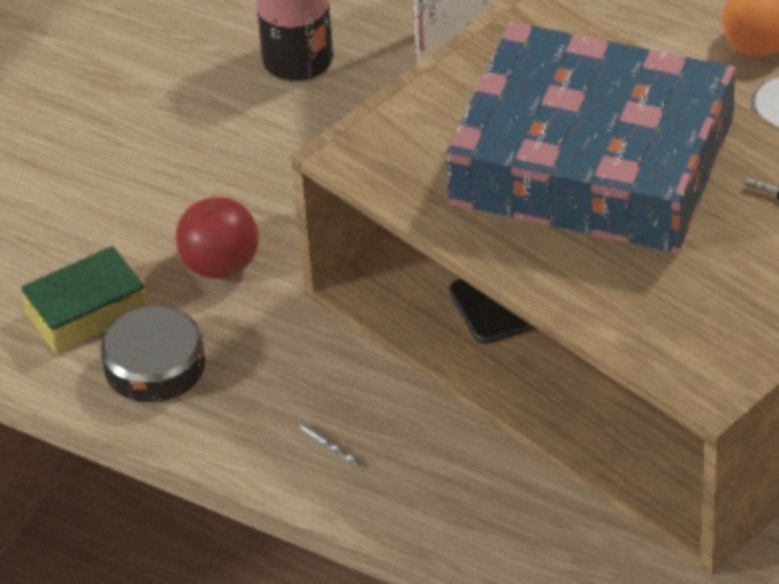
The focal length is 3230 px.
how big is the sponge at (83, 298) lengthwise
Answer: 0.09 m
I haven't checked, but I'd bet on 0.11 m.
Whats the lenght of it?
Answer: 0.09 m
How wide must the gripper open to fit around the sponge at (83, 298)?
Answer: 0.06 m
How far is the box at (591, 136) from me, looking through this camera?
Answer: 2.57 m
